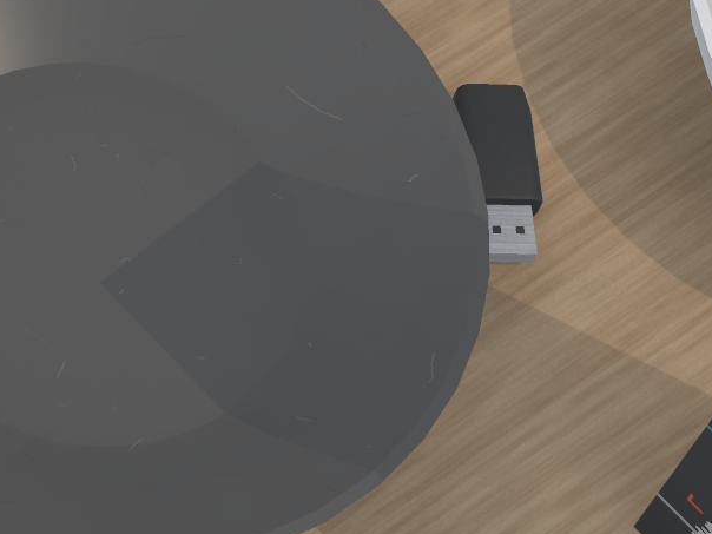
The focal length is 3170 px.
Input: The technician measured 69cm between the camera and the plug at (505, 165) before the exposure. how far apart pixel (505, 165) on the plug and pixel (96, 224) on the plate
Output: 9.1cm
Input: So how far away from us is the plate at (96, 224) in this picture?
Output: 66.9cm
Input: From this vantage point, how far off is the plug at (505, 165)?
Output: 69cm
